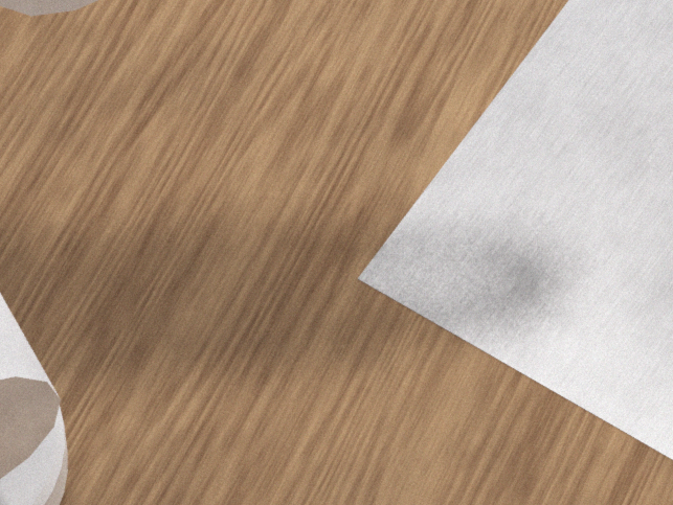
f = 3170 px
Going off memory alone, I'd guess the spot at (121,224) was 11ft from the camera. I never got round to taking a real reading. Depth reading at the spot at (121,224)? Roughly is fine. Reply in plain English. The range from the camera to the spot at (121,224) is 6ft.
